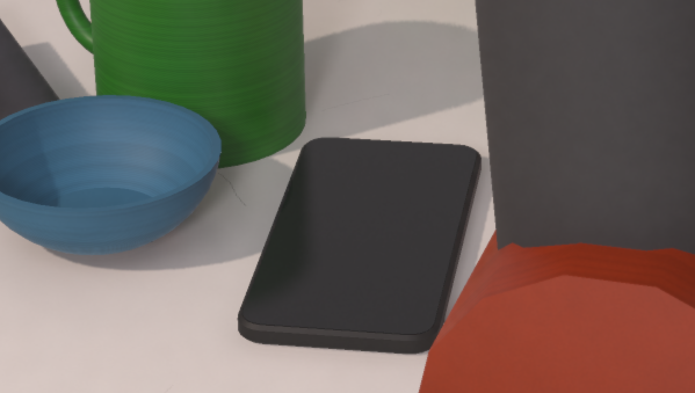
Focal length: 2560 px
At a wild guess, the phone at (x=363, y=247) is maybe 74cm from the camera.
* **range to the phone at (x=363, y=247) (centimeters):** 97.5
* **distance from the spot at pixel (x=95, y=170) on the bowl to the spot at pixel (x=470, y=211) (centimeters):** 15.3
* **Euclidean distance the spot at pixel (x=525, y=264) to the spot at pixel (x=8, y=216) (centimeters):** 39
